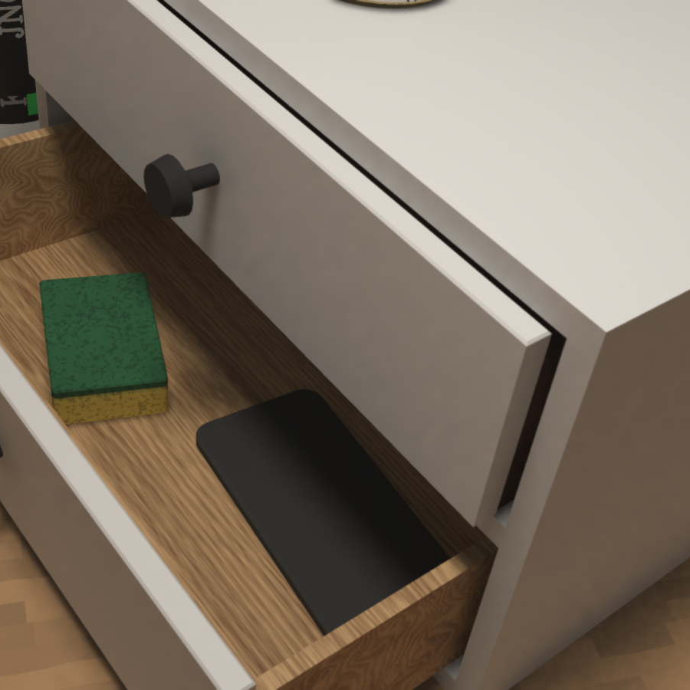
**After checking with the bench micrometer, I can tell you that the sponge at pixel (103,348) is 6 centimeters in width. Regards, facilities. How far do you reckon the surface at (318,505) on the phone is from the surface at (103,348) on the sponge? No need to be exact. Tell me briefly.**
15 centimeters

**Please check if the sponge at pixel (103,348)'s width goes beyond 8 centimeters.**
No.

